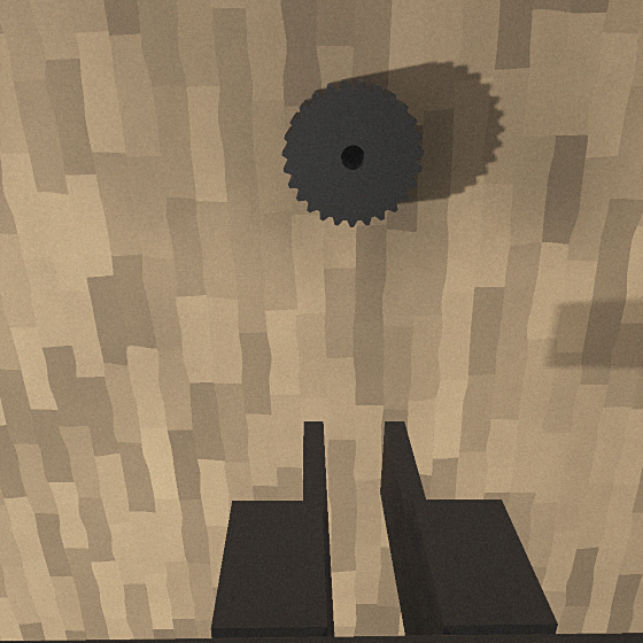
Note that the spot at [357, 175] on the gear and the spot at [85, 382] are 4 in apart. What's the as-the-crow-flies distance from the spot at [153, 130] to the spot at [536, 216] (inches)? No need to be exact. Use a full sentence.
Measured point to point, the spot at [153, 130] and the spot at [536, 216] are 4 in apart.
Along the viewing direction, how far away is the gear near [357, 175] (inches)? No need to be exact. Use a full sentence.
The z-distance from the camera to the gear near [357, 175] is 5 in.
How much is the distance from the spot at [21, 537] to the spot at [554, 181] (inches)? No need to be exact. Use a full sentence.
The 3D distance between the spot at [21, 537] and the spot at [554, 181] comes to 8 in.
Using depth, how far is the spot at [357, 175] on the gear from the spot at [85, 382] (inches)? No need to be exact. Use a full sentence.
Between the spot at [357, 175] on the gear and the spot at [85, 382], the distance is 4 in.
